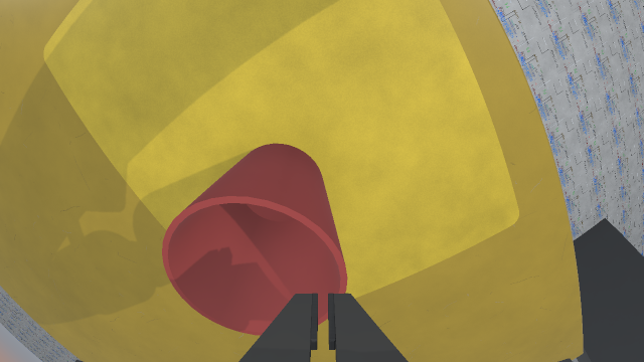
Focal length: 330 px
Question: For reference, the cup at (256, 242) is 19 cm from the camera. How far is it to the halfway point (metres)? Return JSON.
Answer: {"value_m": 0.095}

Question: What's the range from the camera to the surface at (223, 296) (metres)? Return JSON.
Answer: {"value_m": 0.153}

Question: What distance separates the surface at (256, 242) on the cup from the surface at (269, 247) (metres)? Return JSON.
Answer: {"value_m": 0.008}

